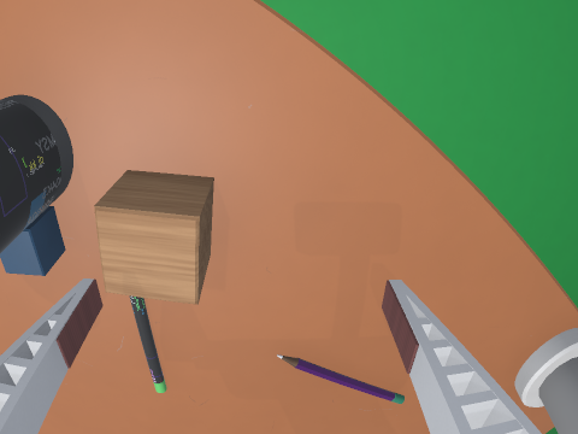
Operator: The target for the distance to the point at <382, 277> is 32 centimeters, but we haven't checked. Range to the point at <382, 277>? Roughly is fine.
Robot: 23 centimeters.
